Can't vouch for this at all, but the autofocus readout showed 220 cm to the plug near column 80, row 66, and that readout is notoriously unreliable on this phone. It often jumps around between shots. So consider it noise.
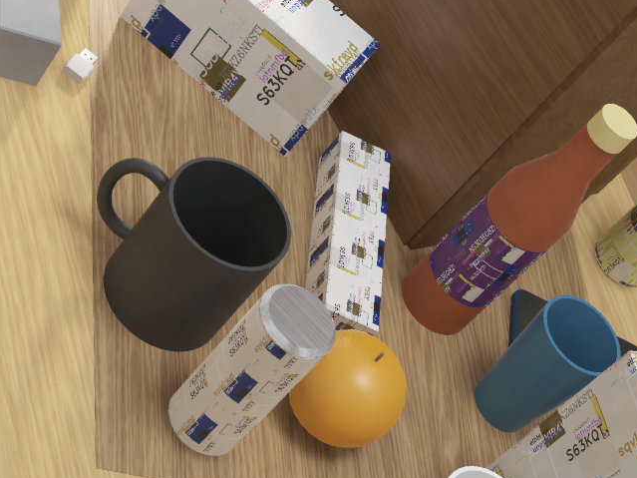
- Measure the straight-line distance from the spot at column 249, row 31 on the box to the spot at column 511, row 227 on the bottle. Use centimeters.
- 24.6 centimetres
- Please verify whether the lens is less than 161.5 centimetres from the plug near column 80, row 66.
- yes
